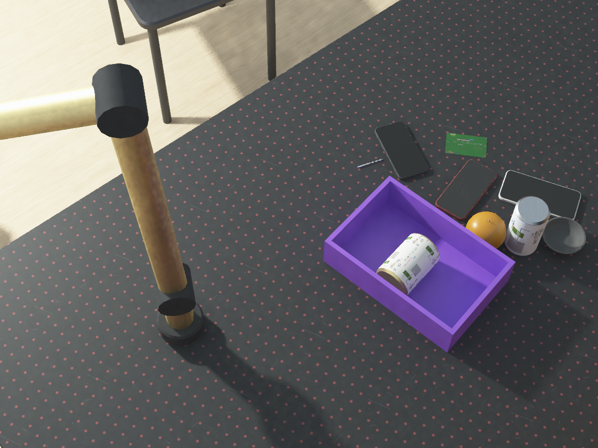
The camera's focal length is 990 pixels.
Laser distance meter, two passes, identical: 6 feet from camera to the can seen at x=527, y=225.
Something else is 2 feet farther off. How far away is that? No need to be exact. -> 8 feet
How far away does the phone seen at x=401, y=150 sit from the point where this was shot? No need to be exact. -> 7 feet
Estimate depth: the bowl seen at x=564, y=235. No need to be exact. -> 6 feet
